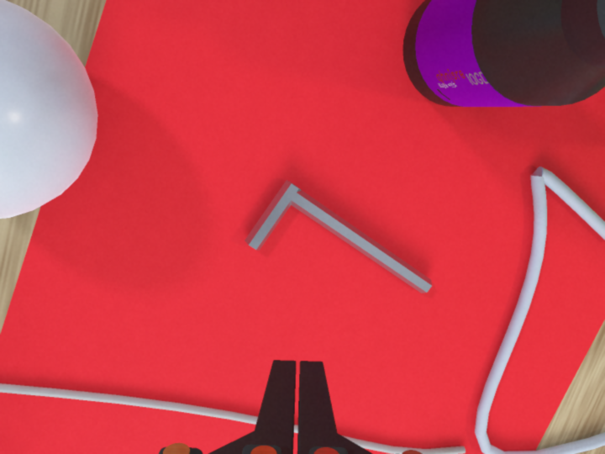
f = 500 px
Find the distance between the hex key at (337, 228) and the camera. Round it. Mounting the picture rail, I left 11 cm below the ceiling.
22 cm
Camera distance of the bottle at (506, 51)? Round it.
14 cm
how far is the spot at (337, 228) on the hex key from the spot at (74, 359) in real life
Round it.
13 cm
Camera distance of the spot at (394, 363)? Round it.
25 cm
